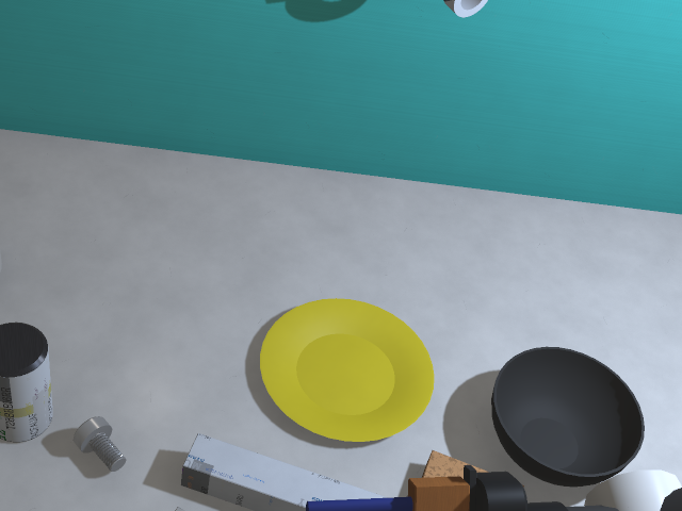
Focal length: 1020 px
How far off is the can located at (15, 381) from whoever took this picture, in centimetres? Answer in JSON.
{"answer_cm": 97.4}
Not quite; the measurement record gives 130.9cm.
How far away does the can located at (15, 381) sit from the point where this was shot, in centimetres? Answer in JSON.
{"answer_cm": 130.9}
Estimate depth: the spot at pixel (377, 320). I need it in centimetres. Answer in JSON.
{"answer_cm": 164.8}
